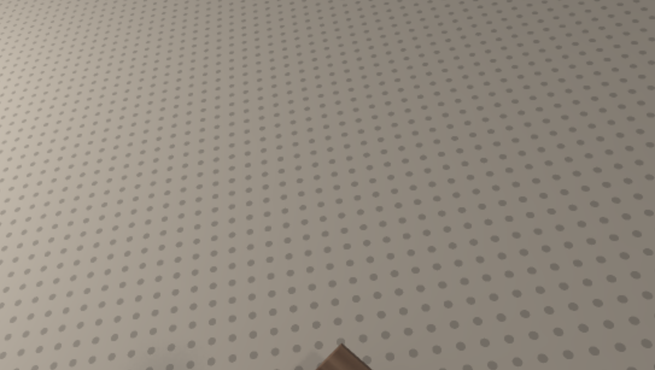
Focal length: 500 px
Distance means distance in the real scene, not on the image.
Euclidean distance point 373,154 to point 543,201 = 113 mm.
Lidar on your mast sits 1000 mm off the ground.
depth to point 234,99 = 419 mm.
